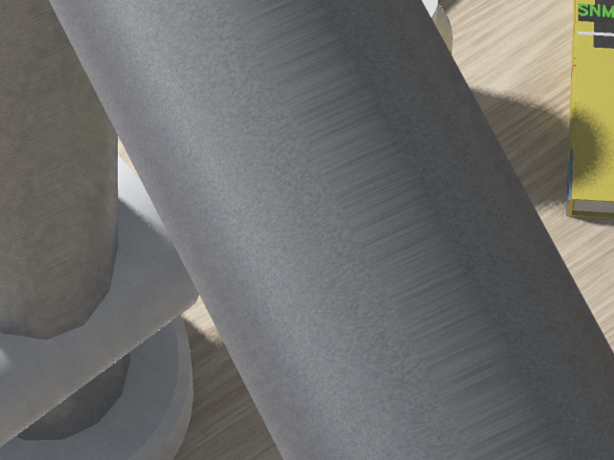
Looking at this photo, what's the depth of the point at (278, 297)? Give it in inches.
Seen from the camera, the point at (278, 297) lies at a depth of 21.1 in.
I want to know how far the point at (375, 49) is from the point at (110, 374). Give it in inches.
The distance from the point at (375, 49) to the point at (110, 374) is 21.9 in.
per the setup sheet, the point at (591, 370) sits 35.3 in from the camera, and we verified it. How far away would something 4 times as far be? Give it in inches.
It works out to 141.2 in.
